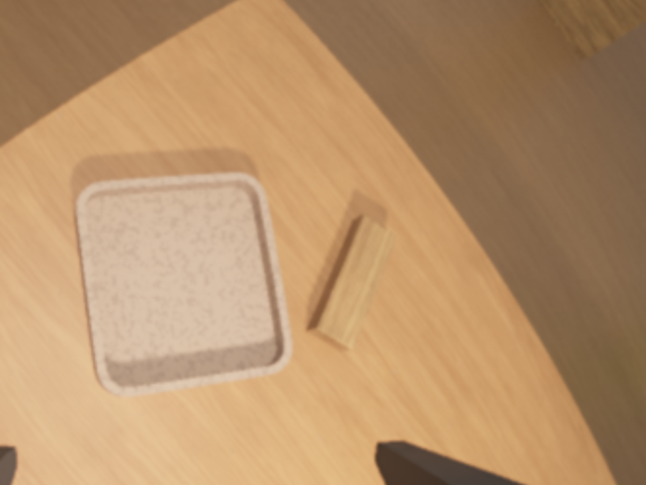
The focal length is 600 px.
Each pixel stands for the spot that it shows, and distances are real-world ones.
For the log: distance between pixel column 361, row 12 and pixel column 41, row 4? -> 76.5 centimetres
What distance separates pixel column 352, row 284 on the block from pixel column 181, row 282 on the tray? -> 13 centimetres
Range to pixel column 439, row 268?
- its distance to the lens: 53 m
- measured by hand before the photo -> It looks closer to 52.9 centimetres, so I'd double-check that 53 m.
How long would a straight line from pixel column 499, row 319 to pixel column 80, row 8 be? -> 101.3 centimetres
